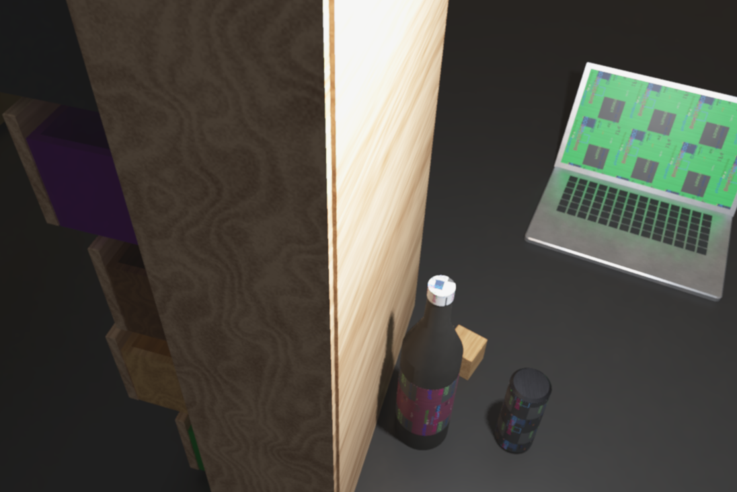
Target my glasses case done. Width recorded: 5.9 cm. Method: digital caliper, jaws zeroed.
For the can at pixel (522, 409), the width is 5 cm.
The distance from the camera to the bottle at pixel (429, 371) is 84 cm.
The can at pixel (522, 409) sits 89 cm from the camera.
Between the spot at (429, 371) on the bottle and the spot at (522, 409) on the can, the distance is 15 cm.
